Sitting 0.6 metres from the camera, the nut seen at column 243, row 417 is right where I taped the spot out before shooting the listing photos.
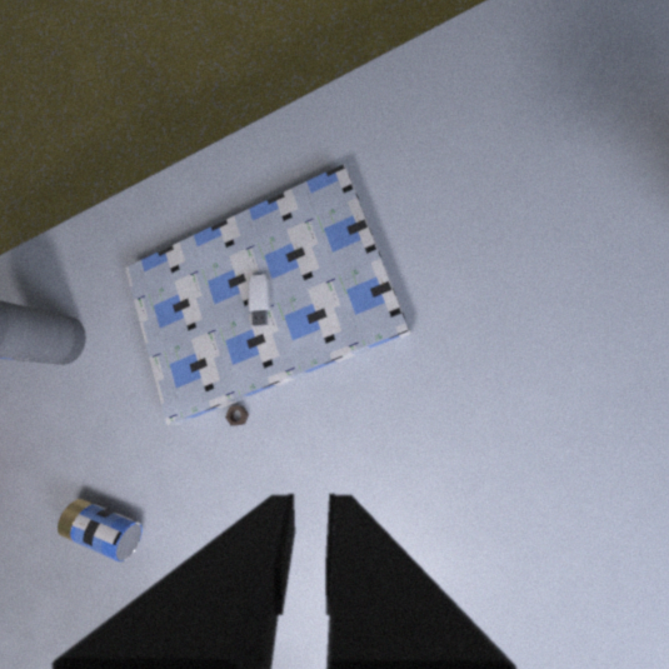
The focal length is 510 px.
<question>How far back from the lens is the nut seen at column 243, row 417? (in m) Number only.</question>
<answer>0.6</answer>
